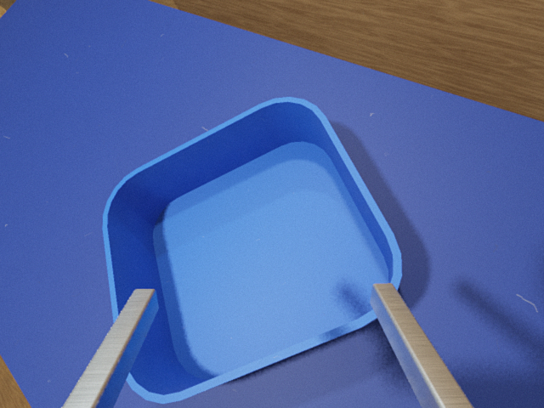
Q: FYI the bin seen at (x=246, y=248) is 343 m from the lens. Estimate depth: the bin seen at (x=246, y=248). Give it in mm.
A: About 343 millimeters, going by the photo. Is 343 m a typo?
